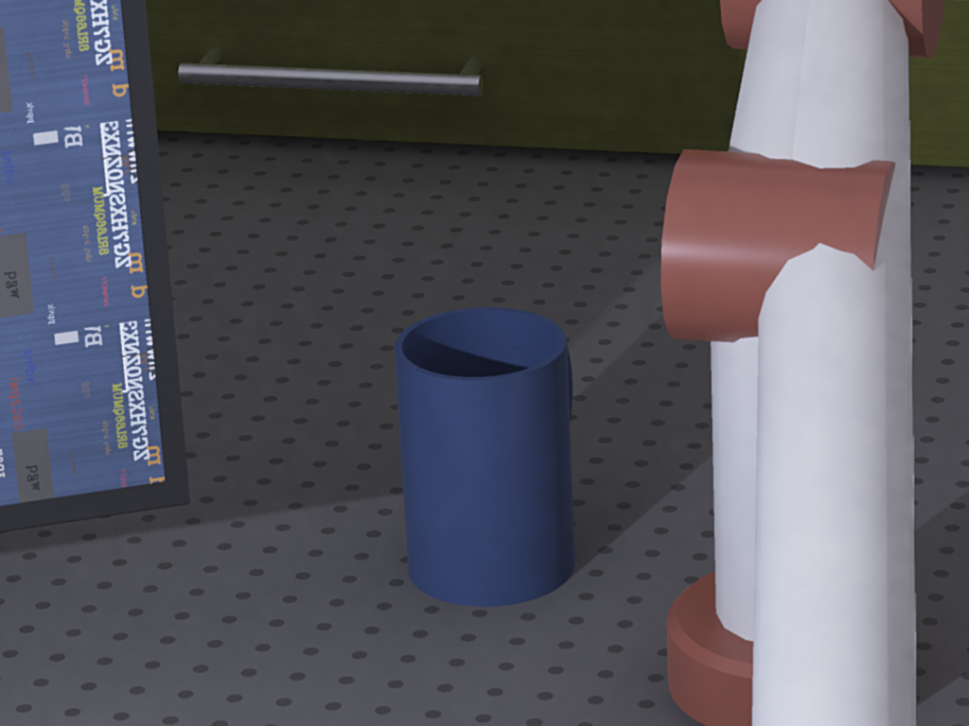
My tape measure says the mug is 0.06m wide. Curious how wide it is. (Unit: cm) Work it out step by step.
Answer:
Real size = 6.0 cm (your figure)
Answer: 6.0 cm
